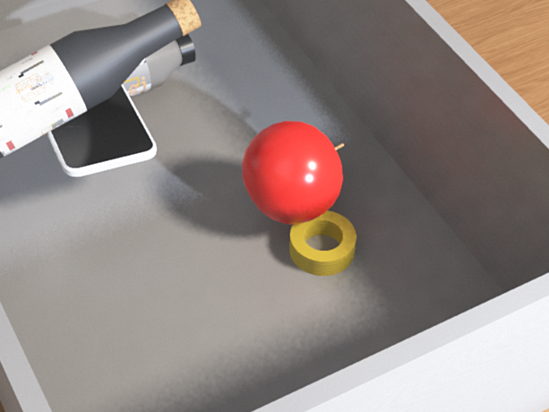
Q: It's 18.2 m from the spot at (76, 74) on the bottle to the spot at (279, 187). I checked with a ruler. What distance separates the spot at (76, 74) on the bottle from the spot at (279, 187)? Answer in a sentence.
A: 18.2 m can't be right. It looks like about 18.2 cm.
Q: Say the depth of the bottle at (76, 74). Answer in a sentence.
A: It's 85.7 cm away.
